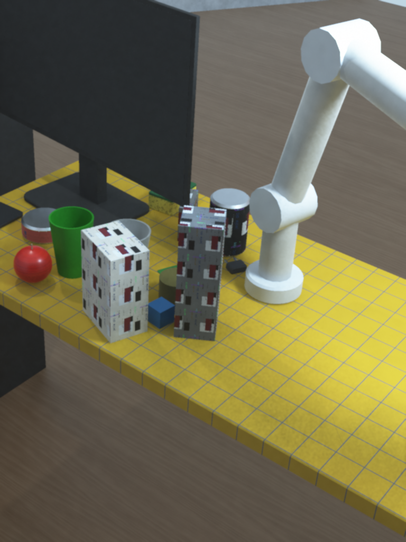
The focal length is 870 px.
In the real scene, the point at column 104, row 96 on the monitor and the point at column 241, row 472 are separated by 107.4 centimetres, point to point.
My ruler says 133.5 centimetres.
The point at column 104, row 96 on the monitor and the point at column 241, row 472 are 133.5 centimetres apart.
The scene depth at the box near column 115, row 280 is 164.3 centimetres.
